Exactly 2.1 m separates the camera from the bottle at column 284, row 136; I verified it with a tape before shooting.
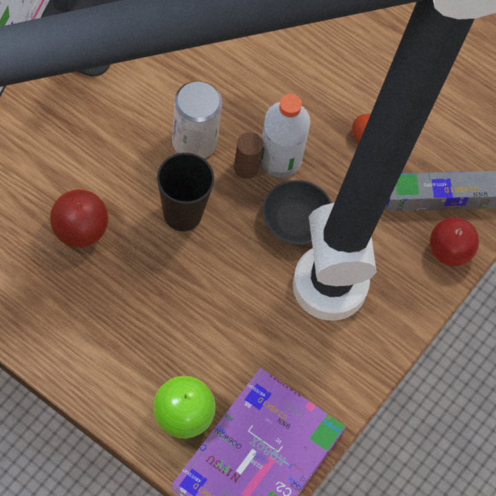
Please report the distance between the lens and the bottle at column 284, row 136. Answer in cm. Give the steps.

Depth = 210.0 cm (given)
So the depth is 210.0 cm.
